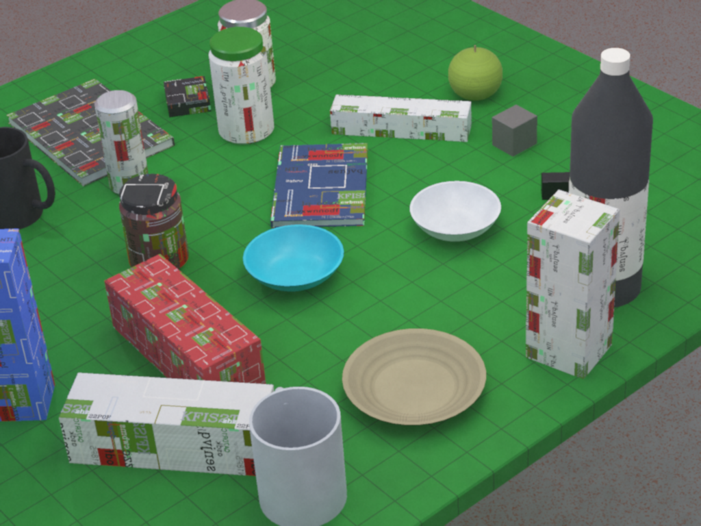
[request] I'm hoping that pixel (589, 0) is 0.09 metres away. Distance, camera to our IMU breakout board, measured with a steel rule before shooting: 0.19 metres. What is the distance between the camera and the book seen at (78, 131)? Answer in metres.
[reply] 2.15 metres
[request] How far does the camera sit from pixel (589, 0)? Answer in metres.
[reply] 3.75 metres
